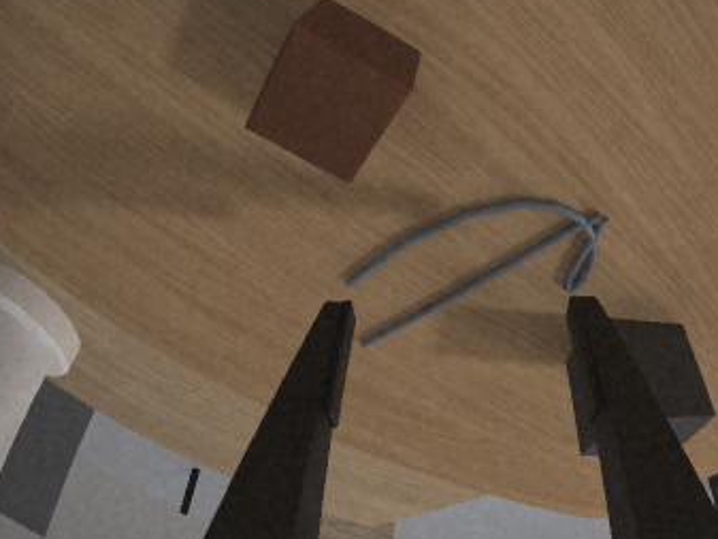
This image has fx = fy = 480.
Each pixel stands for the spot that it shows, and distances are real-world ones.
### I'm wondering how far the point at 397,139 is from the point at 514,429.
around 206 mm

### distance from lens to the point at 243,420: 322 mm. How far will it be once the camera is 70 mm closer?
252 mm

